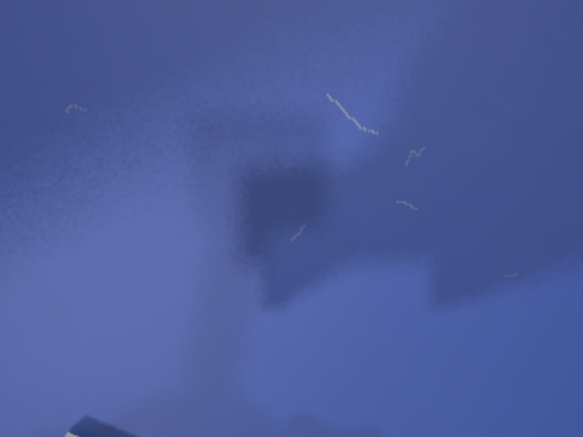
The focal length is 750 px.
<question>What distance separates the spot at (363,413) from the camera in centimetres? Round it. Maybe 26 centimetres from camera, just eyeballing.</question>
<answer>The distance between the lens and the spot at (363,413) is 24 centimetres.</answer>
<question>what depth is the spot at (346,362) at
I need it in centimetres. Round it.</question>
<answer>The z-distance from the camera to the spot at (346,362) is 23 centimetres.</answer>
